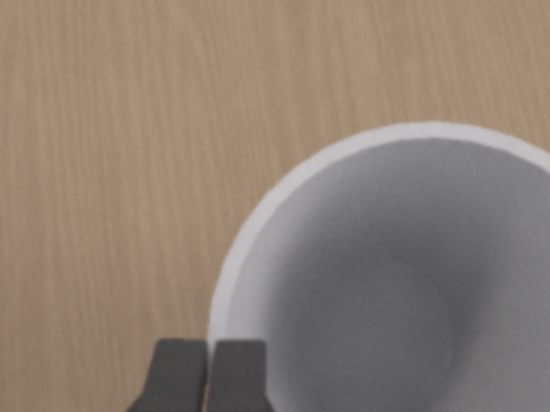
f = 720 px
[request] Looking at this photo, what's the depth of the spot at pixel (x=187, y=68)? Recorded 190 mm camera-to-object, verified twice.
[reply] 190 mm
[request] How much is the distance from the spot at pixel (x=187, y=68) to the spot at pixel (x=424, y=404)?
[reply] about 103 mm
